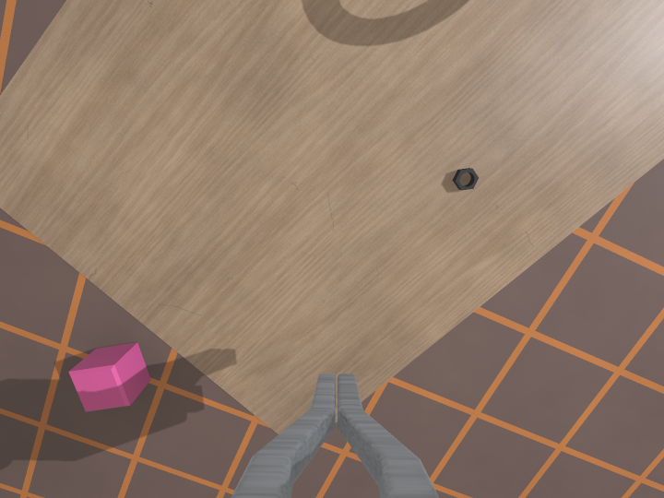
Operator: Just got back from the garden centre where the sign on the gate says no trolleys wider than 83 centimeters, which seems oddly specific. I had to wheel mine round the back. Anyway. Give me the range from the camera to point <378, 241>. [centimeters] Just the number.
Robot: 18.6
